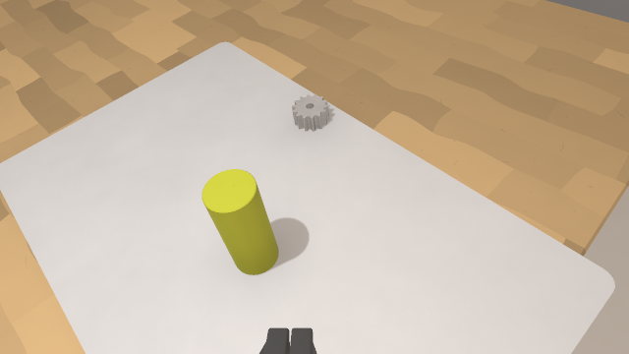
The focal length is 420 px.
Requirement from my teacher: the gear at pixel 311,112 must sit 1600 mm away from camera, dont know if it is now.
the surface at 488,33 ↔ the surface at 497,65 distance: 56 mm
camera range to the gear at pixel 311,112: 363 mm
